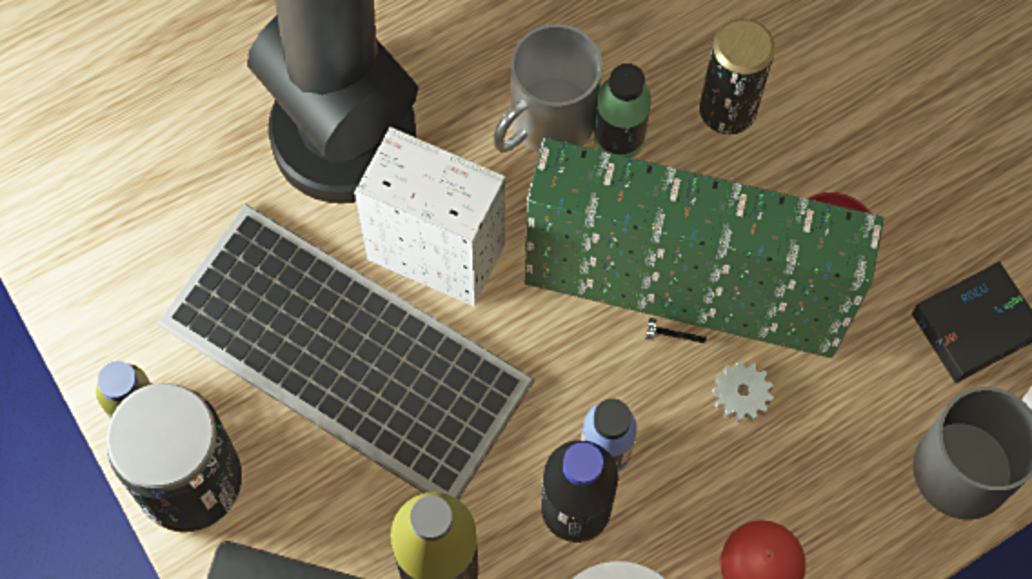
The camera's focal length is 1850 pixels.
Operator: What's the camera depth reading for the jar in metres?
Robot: 1.4 meters
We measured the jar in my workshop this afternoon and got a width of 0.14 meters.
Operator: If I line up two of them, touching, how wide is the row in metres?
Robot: 0.28 meters
